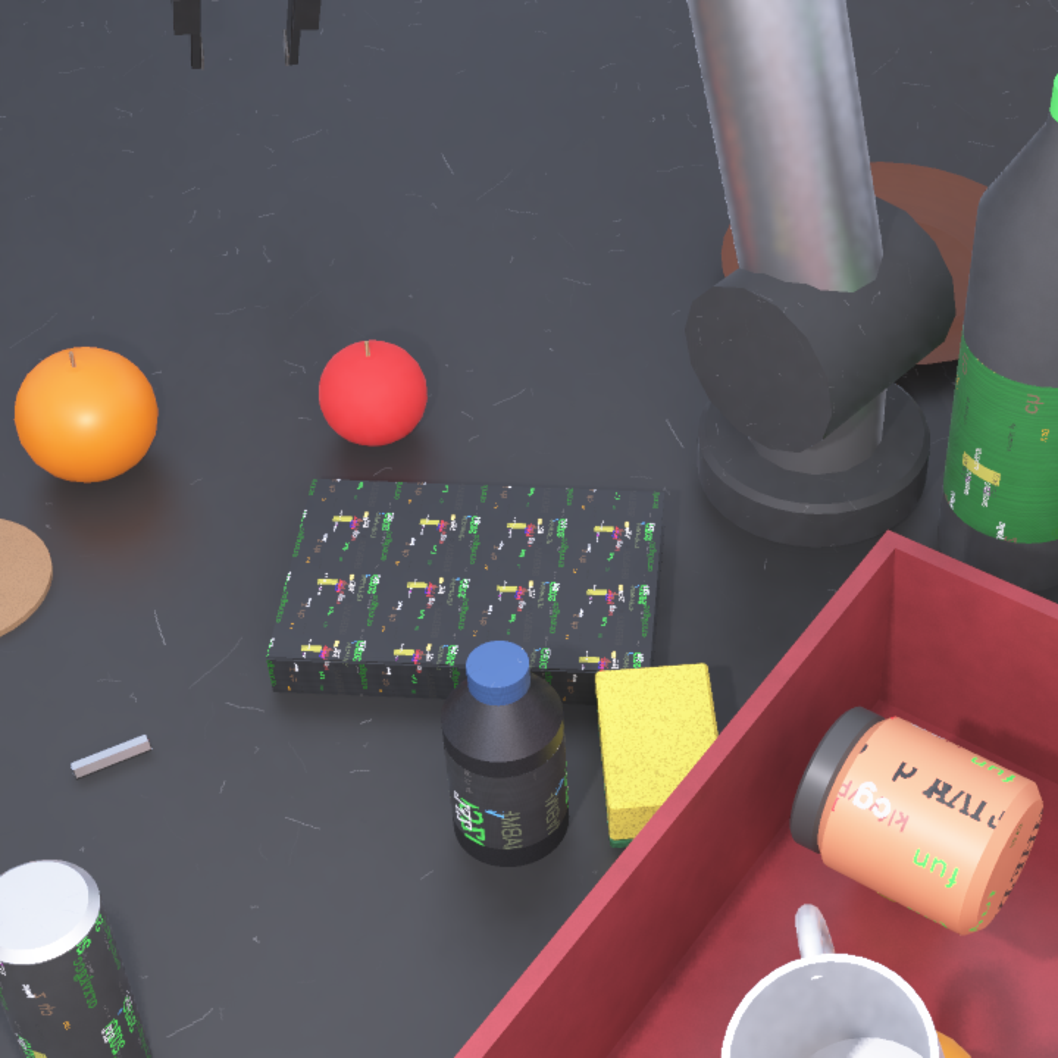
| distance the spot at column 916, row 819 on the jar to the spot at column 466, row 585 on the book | 13.4 inches |
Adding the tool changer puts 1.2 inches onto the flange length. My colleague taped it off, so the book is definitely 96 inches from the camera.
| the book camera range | 96 inches |
